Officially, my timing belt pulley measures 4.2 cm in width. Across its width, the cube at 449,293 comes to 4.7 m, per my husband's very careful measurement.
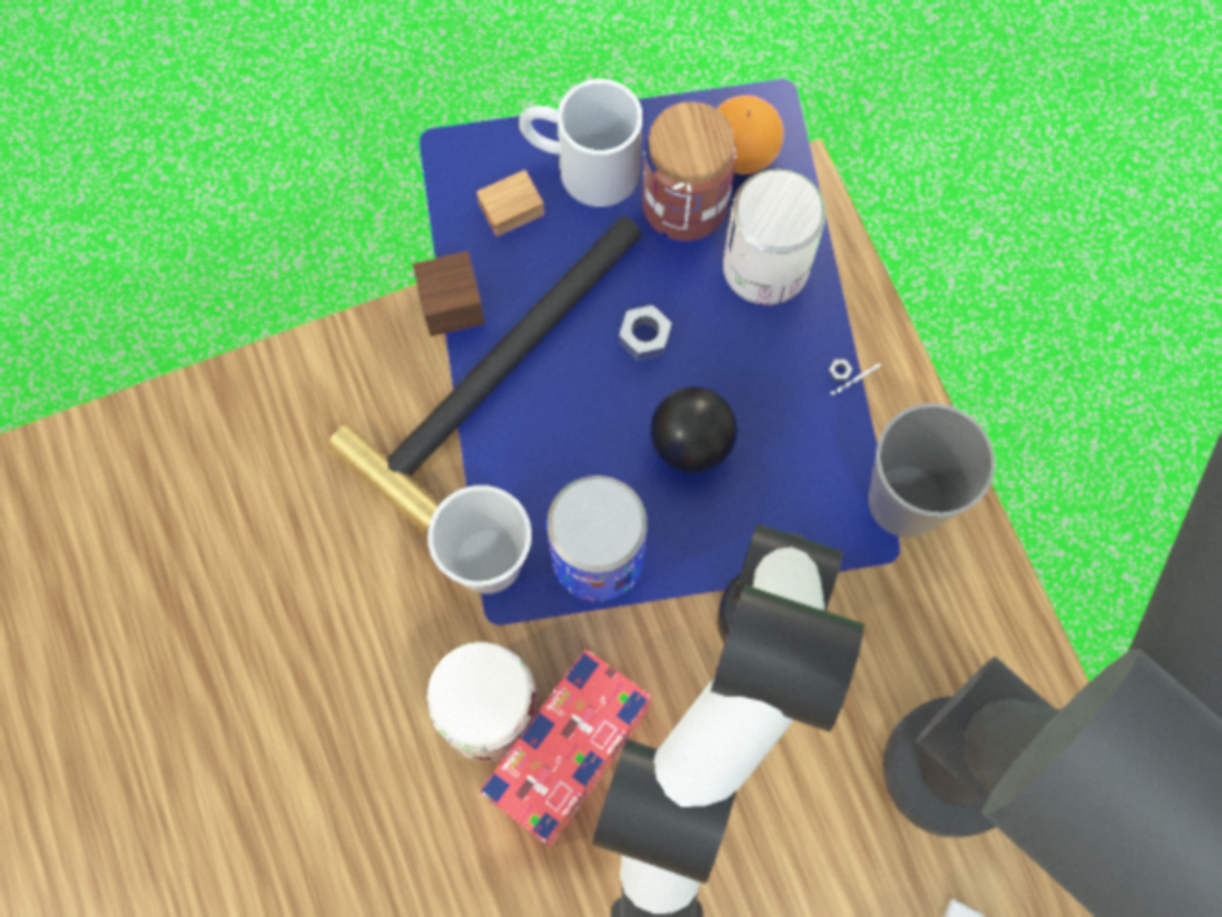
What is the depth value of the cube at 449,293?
approx. 122.7 cm
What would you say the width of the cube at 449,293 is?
About 4.7 cm, going by the photo. Is 4.7 m a typo?
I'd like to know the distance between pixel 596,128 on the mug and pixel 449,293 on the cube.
approx. 21 cm
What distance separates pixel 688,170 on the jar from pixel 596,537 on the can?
approx. 30.8 cm
